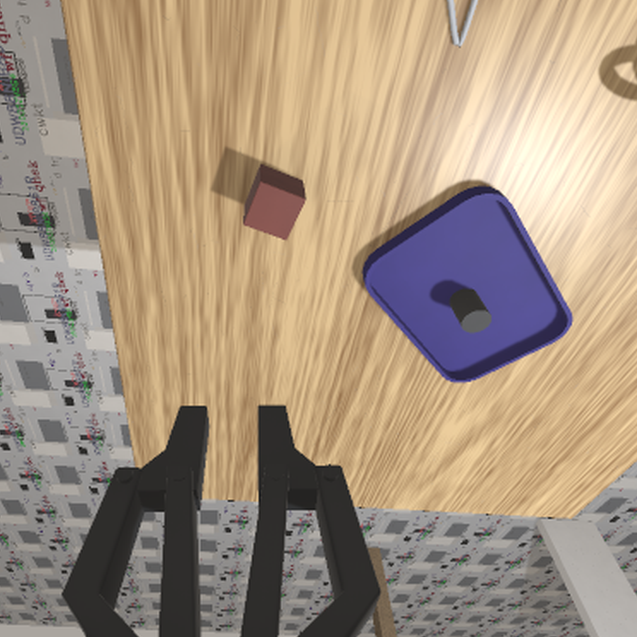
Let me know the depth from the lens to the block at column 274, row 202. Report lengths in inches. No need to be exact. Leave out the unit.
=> 14
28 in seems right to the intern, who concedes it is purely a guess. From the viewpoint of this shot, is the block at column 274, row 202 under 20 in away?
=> yes
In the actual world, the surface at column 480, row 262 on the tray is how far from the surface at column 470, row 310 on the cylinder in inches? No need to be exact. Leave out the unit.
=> 2
